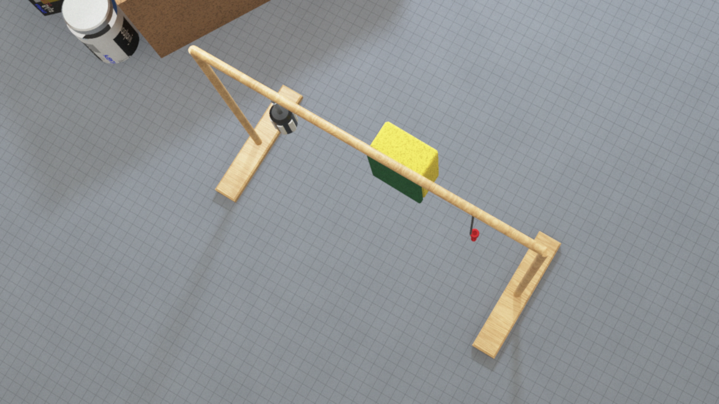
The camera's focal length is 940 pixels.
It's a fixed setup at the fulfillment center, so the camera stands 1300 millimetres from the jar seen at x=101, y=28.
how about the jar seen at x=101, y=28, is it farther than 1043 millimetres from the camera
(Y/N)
Y
